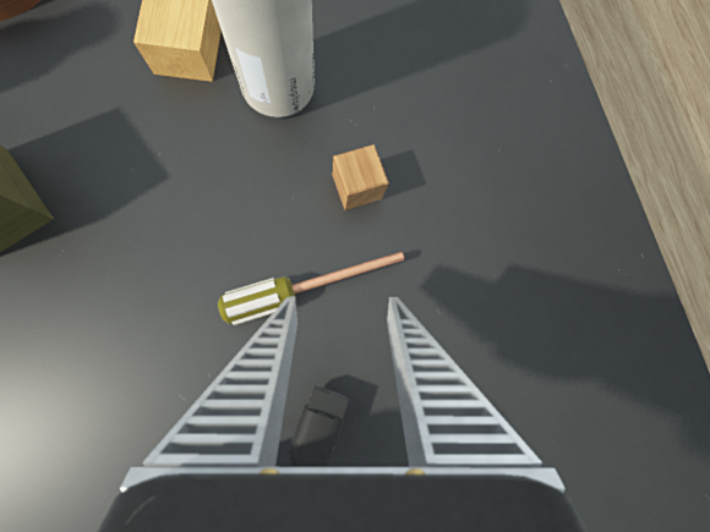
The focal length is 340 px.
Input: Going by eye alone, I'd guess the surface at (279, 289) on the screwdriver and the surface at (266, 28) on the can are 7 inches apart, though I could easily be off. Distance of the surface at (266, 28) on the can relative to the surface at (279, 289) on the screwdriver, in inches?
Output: 5.5
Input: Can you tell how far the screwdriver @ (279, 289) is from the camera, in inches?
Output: 8.3
